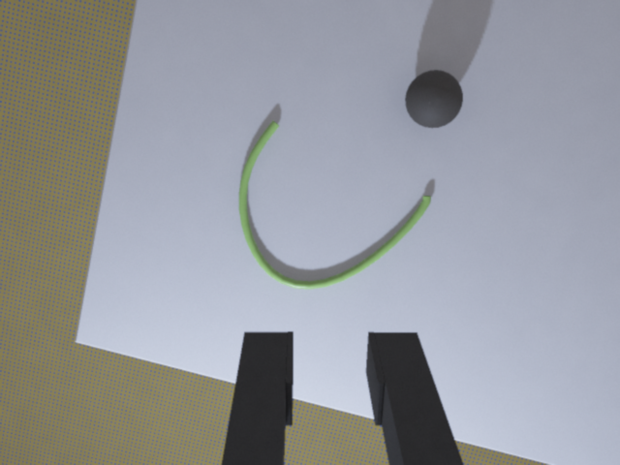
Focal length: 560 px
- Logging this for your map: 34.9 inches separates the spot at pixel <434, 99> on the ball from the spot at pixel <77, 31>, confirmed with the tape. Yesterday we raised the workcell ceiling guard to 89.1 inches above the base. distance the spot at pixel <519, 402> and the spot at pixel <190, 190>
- 11.7 inches
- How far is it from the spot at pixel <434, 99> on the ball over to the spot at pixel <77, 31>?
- 34.9 inches
